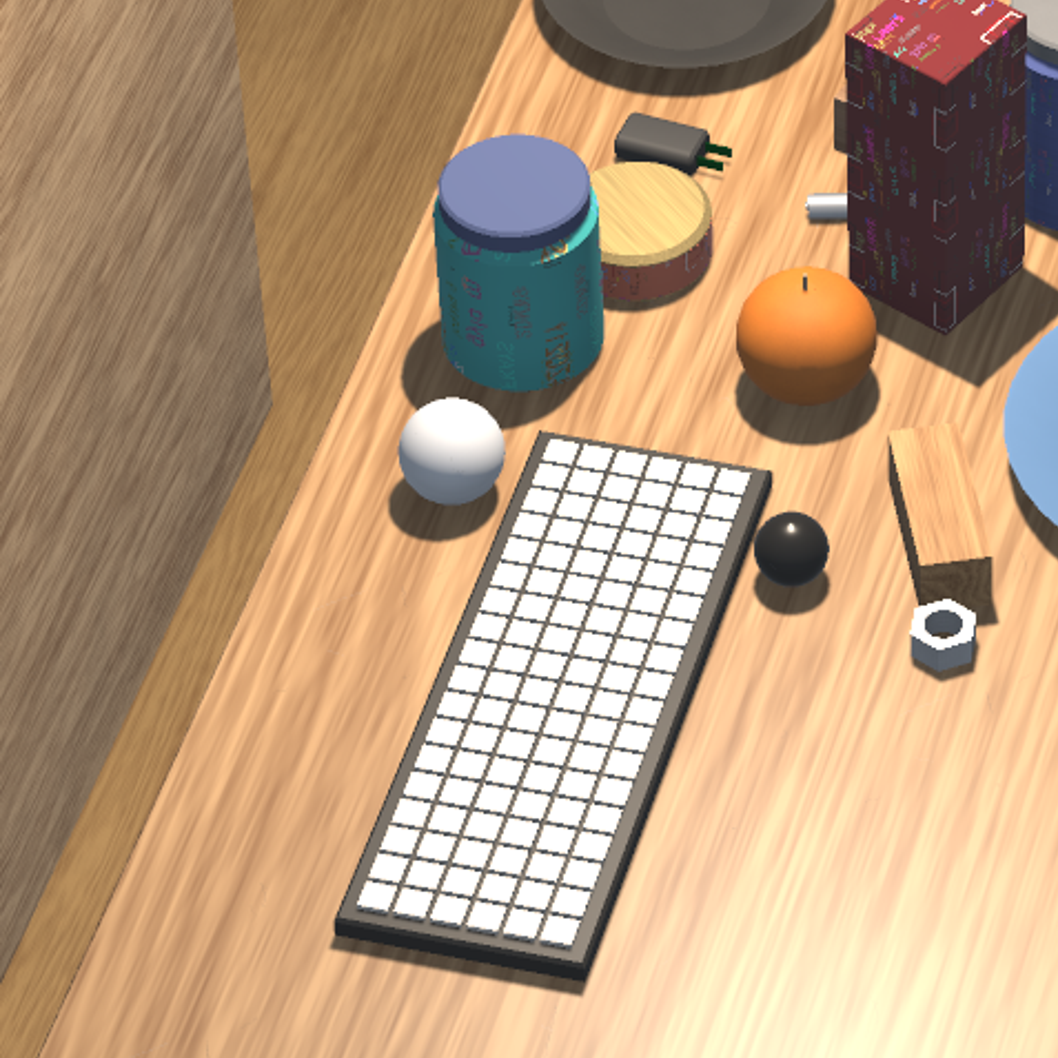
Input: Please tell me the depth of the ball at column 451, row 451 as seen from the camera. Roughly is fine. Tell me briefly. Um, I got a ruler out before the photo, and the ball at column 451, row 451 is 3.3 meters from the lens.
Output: 3.3 meters.
